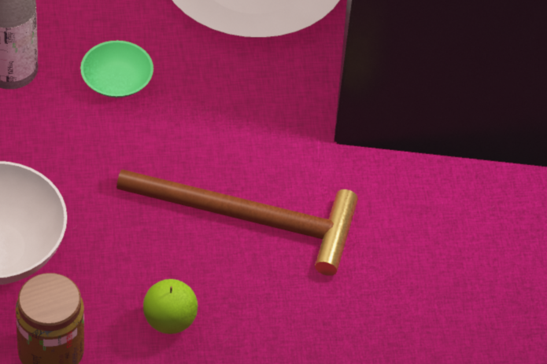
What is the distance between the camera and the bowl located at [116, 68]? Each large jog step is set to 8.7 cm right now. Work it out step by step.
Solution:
True span ≈ 9.0 cm
Edges: (81, 69), (153, 69)
Span in pixels = 153 − 81 = 72 px
Focal length ≈ 2250 px
Distance = focal length × true span ÷ span in pixels = 2250 × 9.0 ÷ 72 = 281.2 cm
